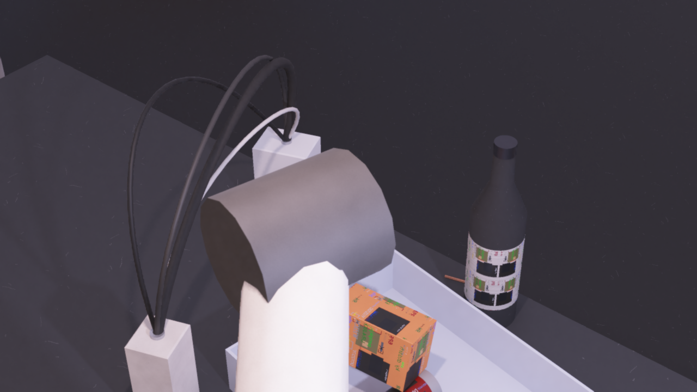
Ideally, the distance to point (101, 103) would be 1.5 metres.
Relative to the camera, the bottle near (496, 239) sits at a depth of 1.5 metres.
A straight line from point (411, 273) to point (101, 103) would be 0.8 metres long.
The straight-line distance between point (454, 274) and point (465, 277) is 0.1 metres.
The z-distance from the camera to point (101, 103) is 2 metres.
